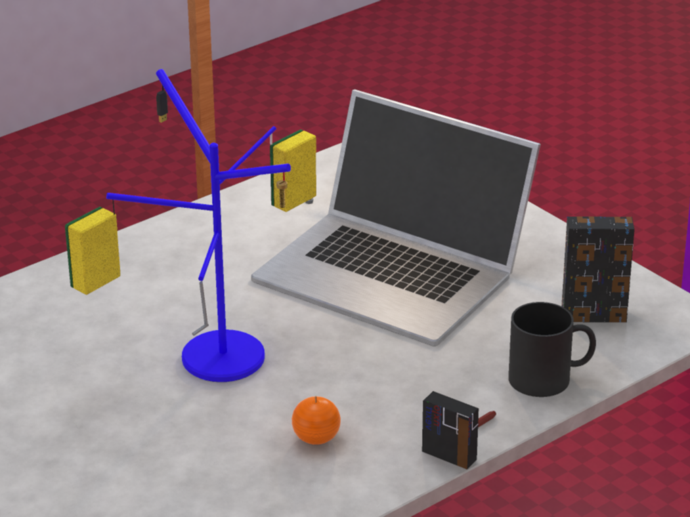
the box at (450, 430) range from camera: 279 cm.
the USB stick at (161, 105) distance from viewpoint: 296 cm.
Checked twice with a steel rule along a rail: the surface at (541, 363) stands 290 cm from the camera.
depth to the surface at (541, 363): 290 cm.
